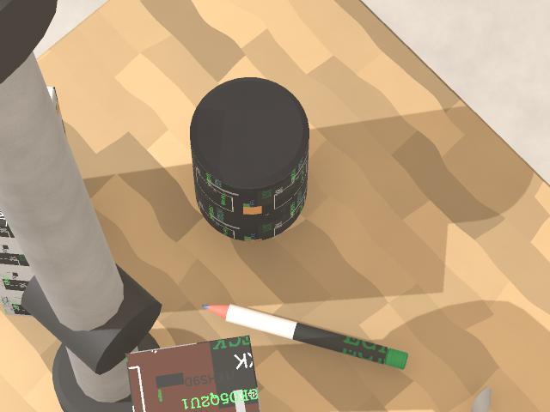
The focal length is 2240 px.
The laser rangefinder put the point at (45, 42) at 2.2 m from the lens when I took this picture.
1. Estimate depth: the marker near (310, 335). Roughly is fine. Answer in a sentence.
It's 1.2 m away.
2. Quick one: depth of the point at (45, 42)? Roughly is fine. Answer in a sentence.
The depth is 2.2 m.
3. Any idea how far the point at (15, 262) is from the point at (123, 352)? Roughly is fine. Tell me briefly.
0.1 m
